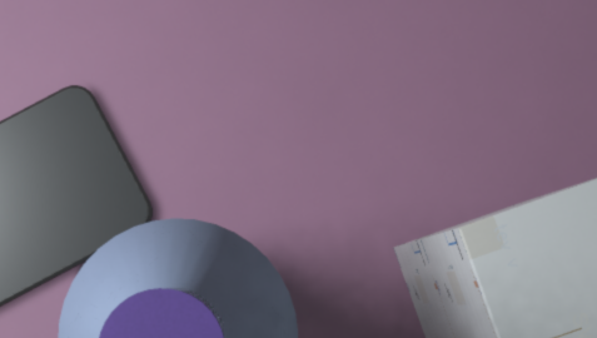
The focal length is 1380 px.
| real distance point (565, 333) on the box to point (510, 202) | 18 cm |
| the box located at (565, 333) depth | 45 cm |
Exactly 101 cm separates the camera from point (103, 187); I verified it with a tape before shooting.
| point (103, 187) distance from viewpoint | 101 cm |
